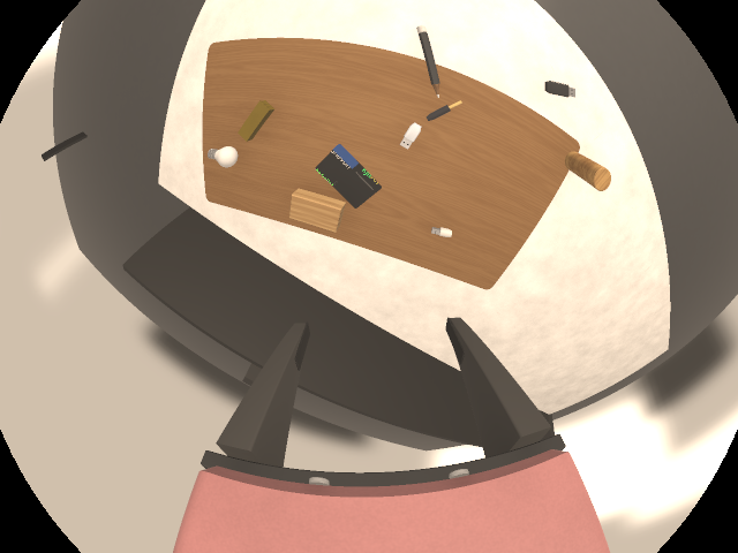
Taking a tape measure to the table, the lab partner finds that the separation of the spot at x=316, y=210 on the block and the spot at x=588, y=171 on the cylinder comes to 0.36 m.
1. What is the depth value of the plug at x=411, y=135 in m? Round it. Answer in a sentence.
It's 0.26 m away.
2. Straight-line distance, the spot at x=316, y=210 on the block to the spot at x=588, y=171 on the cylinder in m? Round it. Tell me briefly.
Straight line: 0.36 m.
